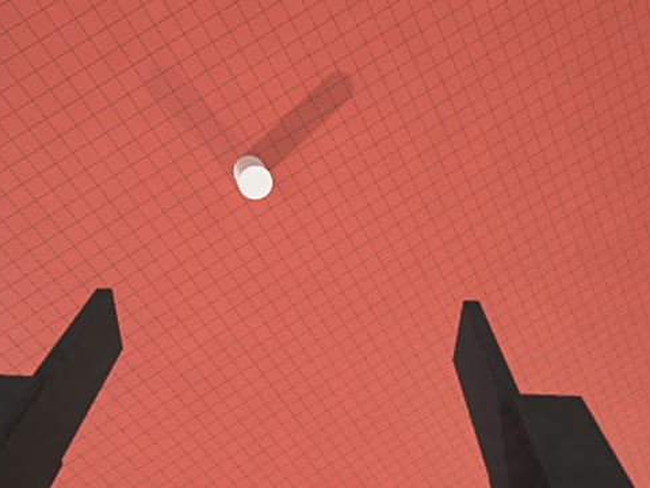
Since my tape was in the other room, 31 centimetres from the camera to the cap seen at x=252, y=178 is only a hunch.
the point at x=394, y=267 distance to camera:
33 centimetres
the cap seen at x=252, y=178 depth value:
25.9 centimetres
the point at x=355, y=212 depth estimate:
31.2 centimetres
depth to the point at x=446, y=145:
31.2 centimetres
